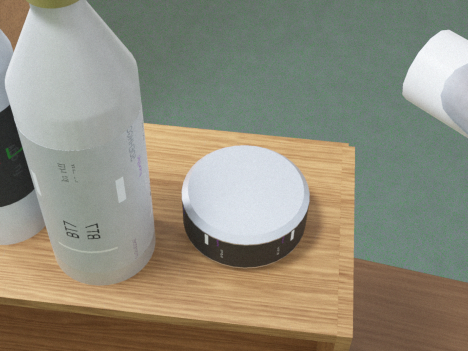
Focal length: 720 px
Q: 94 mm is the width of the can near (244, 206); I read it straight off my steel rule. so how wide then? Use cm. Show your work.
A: Real size ~ 9.4 cm (your figure)
Answer: 9.4 cm
